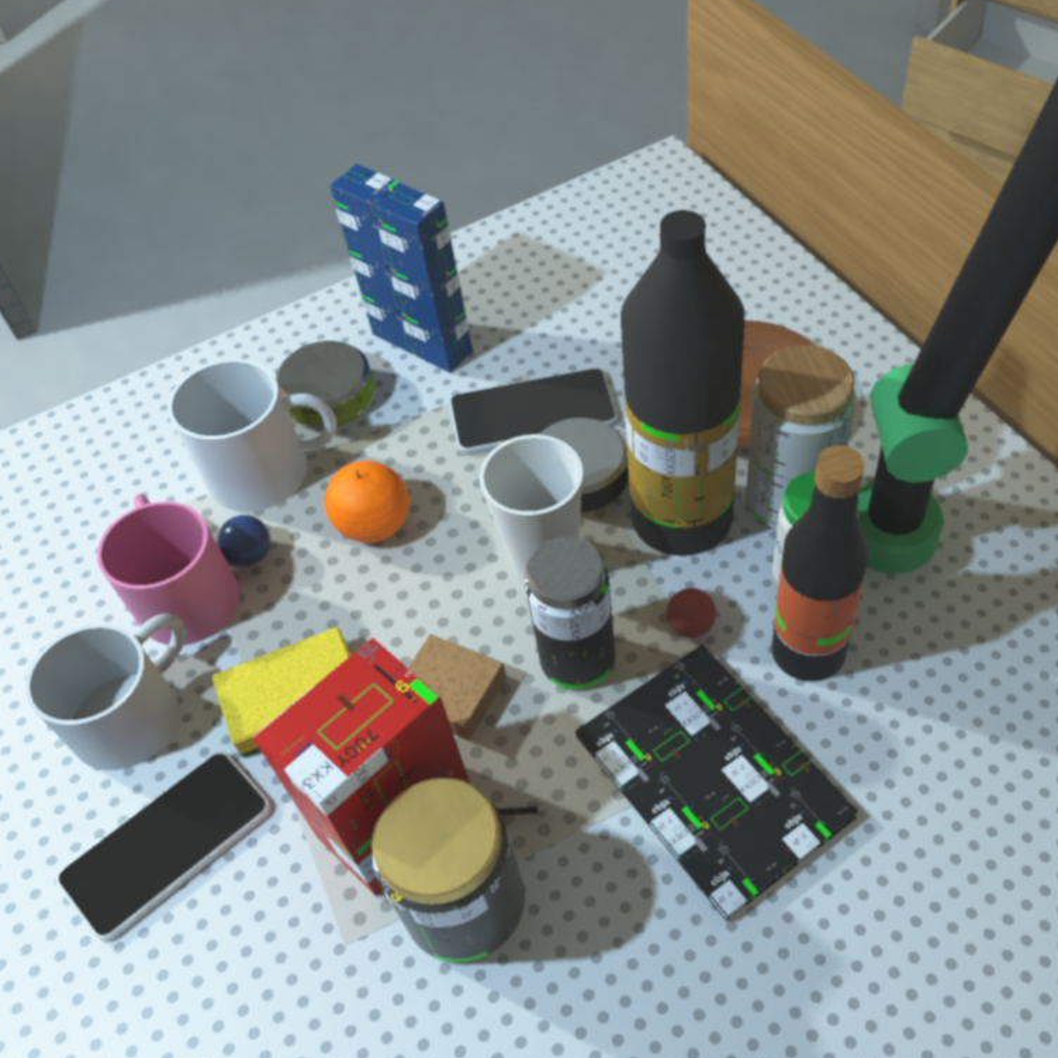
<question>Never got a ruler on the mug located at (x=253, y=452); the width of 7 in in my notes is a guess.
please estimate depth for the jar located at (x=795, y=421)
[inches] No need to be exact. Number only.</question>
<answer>36</answer>
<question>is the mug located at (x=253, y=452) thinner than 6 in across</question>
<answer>Yes</answer>
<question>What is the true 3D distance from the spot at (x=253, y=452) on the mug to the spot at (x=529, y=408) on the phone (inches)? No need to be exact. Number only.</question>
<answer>10</answer>
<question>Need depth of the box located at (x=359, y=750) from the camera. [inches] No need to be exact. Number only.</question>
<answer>29</answer>
